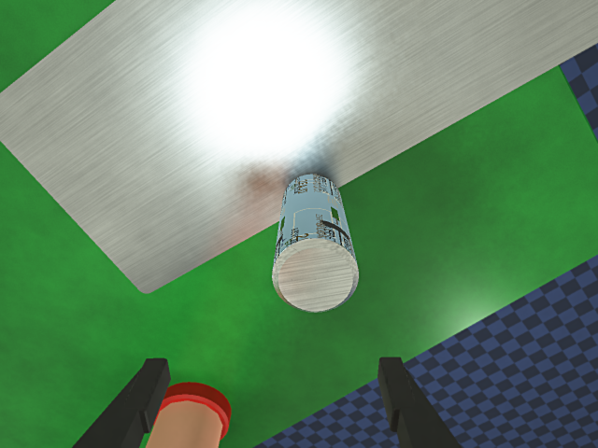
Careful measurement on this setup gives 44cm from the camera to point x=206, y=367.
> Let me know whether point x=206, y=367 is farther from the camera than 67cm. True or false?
false
